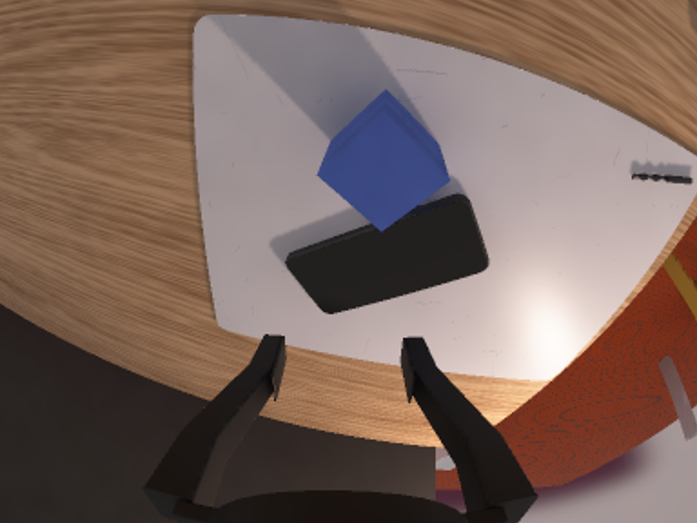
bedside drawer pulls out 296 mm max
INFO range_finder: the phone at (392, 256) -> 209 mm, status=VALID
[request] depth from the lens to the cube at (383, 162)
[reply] 135 mm from the camera.
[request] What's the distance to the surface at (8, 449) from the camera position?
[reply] 315 mm.
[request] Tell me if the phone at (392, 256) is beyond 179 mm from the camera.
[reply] Yep.
